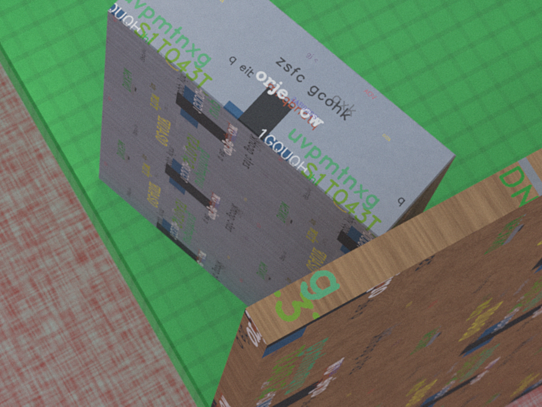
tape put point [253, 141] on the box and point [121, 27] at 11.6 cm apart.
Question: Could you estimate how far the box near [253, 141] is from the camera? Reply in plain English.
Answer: The depth of the box near [253, 141] is 122.5 cm.

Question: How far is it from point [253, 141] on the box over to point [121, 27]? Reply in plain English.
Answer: The direct distance between point [253, 141] on the box and point [121, 27] works out to 11.6 cm.

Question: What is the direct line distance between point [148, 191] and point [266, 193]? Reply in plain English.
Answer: The straight-line distance between point [148, 191] and point [266, 193] is 21.5 cm.

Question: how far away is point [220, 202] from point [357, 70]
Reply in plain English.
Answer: Going straight from point [357, 70] to point [220, 202] covers 28.1 cm.

